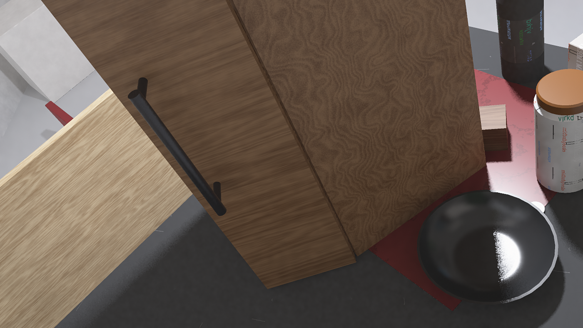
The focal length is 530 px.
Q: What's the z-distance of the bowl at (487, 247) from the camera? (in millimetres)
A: 645
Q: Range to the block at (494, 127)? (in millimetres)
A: 707
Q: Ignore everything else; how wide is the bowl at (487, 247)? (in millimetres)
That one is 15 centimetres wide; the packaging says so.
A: 150
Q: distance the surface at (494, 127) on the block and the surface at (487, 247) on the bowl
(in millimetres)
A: 161
